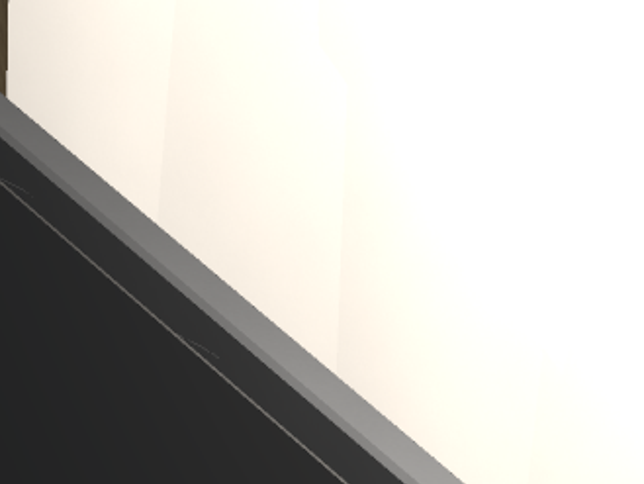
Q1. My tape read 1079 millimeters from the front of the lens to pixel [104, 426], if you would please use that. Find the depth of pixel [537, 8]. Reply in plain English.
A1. The depth of pixel [537, 8] is 1301 millimeters.

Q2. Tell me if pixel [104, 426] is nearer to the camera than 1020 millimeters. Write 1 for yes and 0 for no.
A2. 0

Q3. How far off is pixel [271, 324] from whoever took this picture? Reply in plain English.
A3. In camera coordinates, pixel [271, 324] has a depth of 1025 millimeters.

